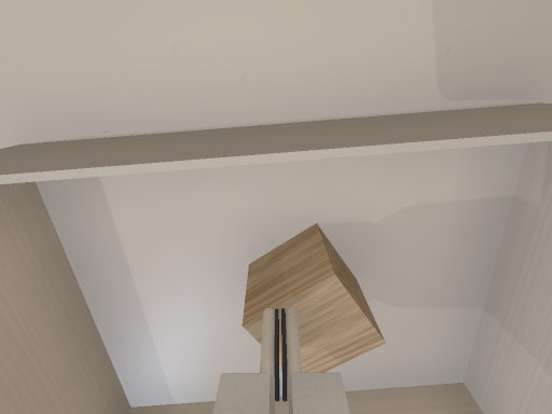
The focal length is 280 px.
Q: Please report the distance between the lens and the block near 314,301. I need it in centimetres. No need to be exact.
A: 12 cm
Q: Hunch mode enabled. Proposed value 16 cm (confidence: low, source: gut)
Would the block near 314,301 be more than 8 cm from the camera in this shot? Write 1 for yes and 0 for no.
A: 1
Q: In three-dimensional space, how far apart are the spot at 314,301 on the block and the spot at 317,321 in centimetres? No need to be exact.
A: 1 cm
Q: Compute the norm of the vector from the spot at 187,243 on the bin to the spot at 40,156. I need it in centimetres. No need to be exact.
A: 8 cm
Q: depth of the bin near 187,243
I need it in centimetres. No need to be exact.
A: 16 cm
